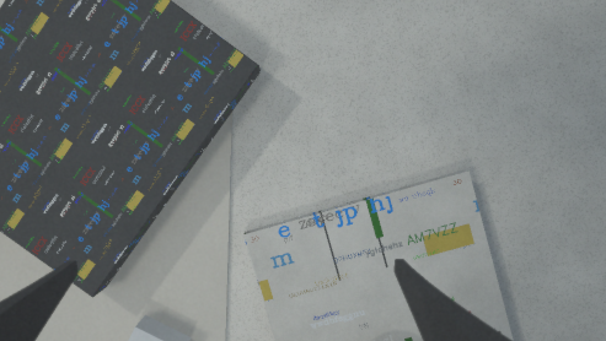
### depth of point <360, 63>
Measured from the camera, point <360, 63> is 272 mm away.

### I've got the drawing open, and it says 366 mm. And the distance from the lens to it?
Relative to the camera, point <360, 63> sits at a depth of 366 mm.

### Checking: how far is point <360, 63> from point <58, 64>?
In the real scene, point <360, 63> and point <58, 64> are separated by 267 mm, point to point.

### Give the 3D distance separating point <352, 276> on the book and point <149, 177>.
From point <352, 276> on the book to point <149, 177> it is 204 mm.

